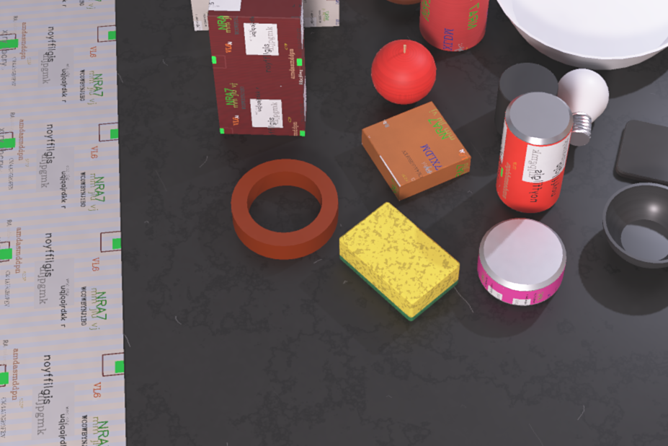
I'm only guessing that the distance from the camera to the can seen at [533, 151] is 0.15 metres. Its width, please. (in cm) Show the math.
Depth ≈ 144.9 cm
Endpoints: (500, 148), (566, 156)
Span in pixels = √((566 − 500)² + (156 − 148)²) = 66 px
Focal length ≈ 1480 px
True span = depth × span in pixels ÷ focal length = 144.9 × 66 ÷ 1480 = 6.5 cm
